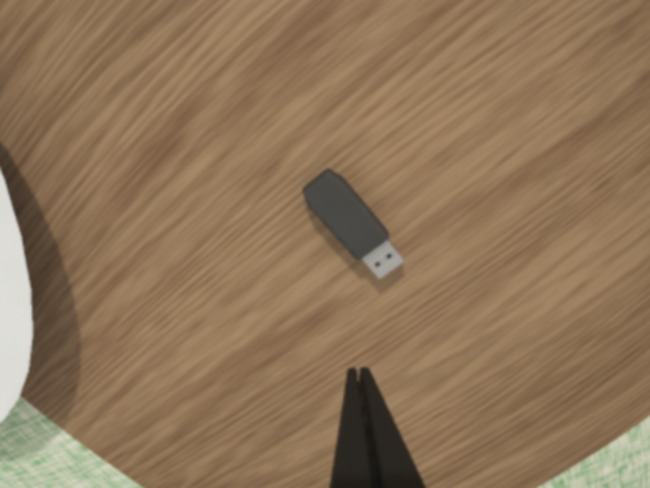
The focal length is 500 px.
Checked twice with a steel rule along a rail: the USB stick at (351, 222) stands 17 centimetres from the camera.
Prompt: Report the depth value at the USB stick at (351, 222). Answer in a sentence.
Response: The answer is 17 centimetres.

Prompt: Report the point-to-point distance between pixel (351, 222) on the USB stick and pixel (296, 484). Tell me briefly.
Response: Straight line: 15.1 centimetres.

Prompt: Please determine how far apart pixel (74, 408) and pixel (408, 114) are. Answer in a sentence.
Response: It comes to 20.2 centimetres.

